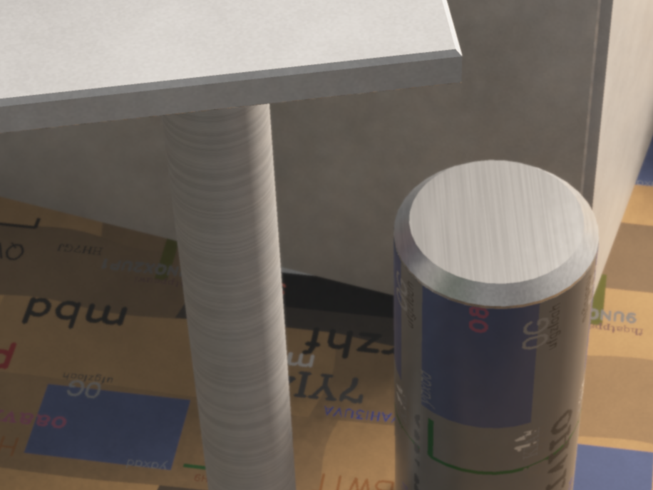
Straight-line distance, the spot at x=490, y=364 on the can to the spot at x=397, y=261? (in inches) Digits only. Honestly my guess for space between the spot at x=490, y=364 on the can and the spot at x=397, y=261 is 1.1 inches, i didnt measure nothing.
1.4
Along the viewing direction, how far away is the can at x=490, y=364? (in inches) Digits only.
19.1
